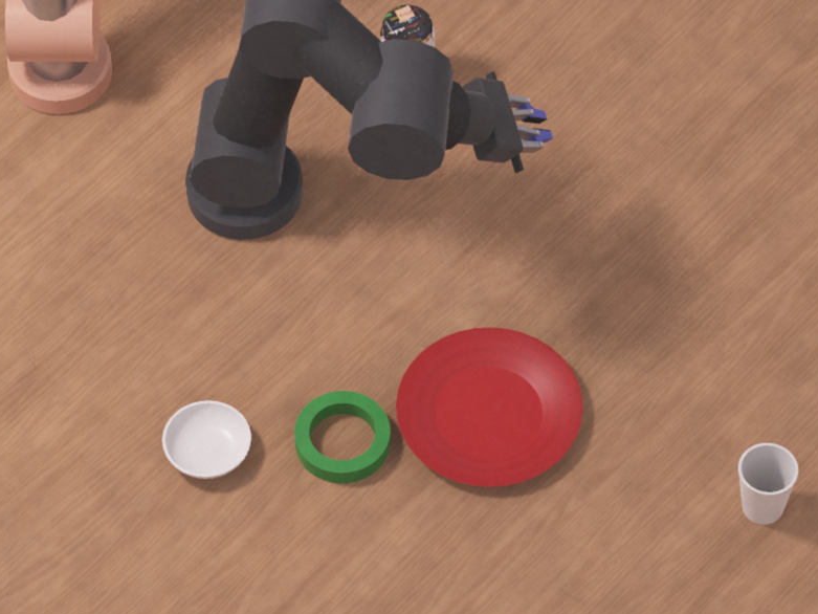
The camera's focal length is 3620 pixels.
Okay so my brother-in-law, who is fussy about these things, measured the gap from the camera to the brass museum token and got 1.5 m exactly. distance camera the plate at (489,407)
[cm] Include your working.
Actual size ≈ 21.2 cm
Endpoints: (397, 414), (581, 400)
Size in the image = √((581 - 397)² + (414 - 400)²) = 185 px
Depth = focal length · actual size / size in the image = 3620 · 21.2 / 185 = 414.8 cm
